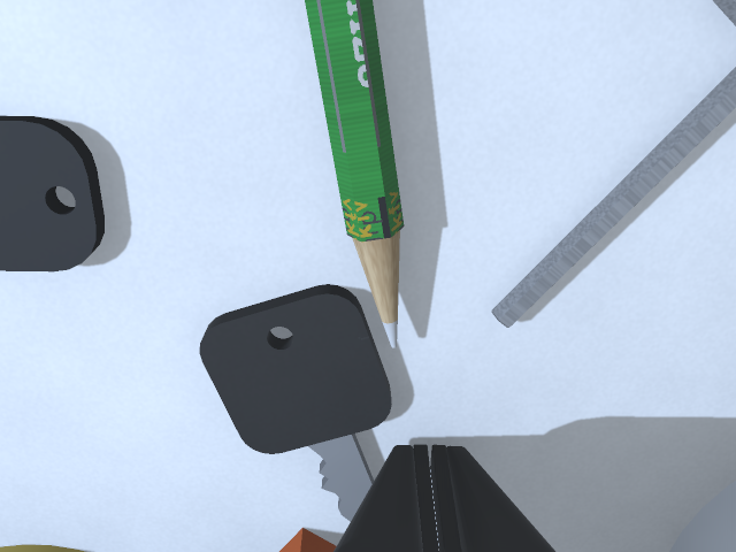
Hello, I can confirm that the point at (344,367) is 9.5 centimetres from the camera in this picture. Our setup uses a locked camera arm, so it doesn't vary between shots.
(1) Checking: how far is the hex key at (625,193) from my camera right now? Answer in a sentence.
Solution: That's 8.4 centimetres.
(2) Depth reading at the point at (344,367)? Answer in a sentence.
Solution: The depth is 9.5 centimetres.
